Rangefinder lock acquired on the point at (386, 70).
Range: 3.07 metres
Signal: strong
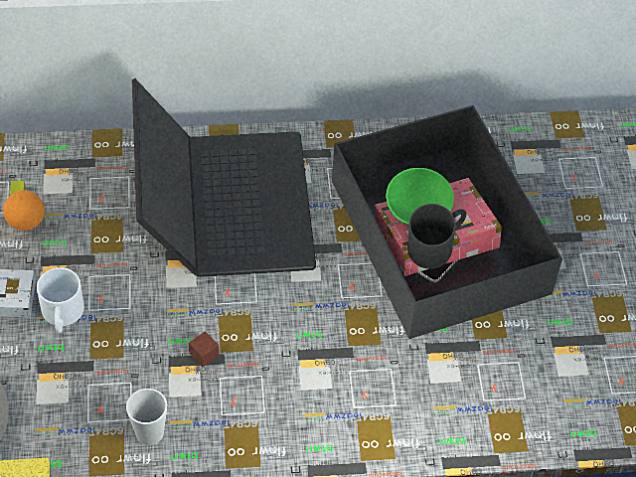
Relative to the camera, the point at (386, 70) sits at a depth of 3.07 metres.
